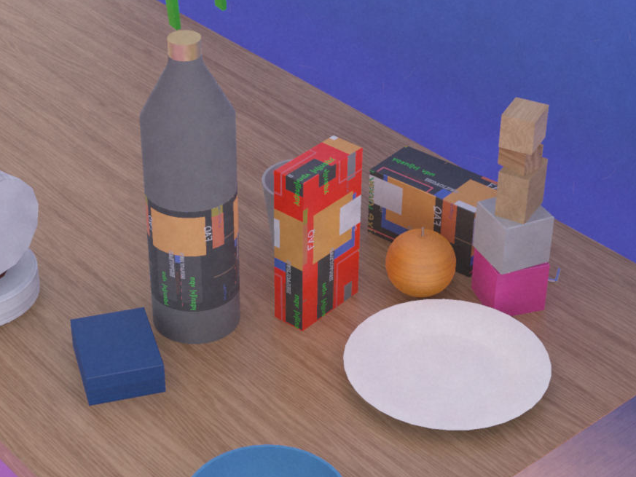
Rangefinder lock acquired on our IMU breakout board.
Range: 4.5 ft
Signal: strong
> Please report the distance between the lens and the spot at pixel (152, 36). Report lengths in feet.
6.5 ft
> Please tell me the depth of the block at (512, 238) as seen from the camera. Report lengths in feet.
4.6 ft
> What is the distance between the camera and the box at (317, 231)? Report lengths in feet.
4.6 ft
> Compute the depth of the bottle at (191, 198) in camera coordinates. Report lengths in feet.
4.3 ft
